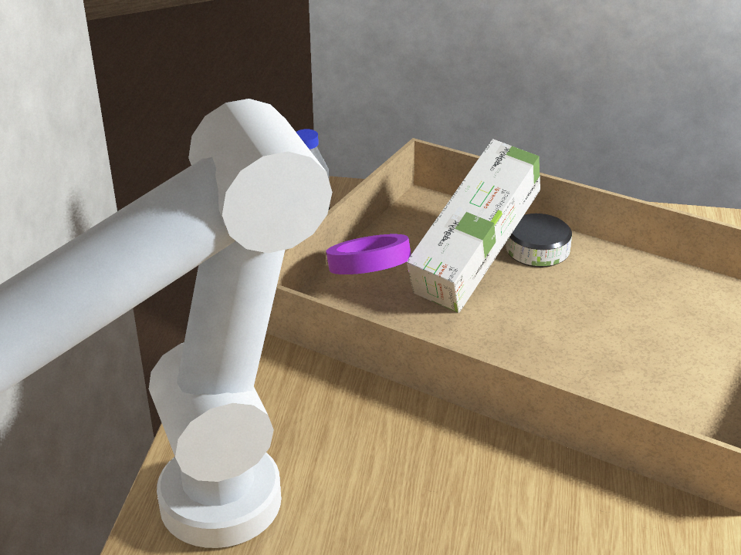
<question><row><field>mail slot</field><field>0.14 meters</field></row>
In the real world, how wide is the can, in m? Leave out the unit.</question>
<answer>0.08</answer>
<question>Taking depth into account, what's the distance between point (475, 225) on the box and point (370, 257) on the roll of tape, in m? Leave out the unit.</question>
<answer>0.14</answer>
